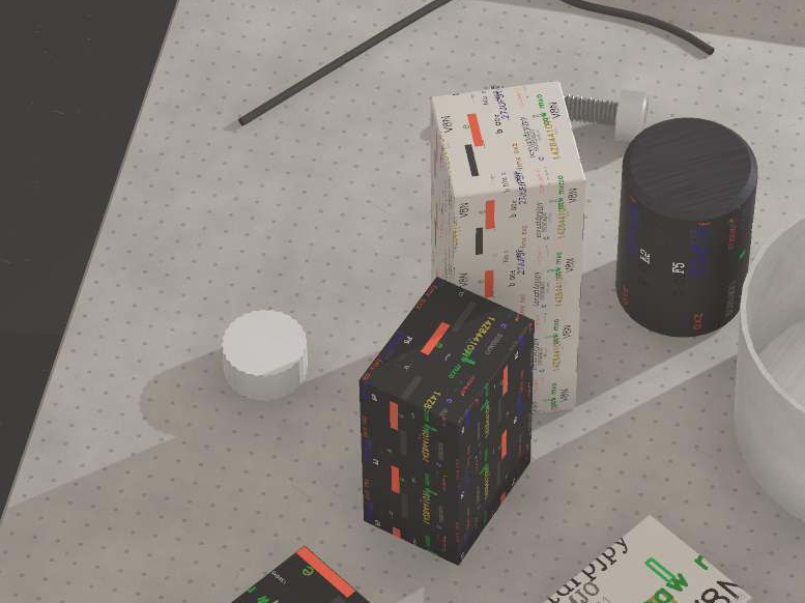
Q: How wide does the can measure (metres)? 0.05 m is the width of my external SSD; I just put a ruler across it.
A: 0.07
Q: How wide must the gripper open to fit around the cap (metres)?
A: 0.05
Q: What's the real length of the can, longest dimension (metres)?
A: 0.13
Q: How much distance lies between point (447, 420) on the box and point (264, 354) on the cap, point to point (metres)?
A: 0.19
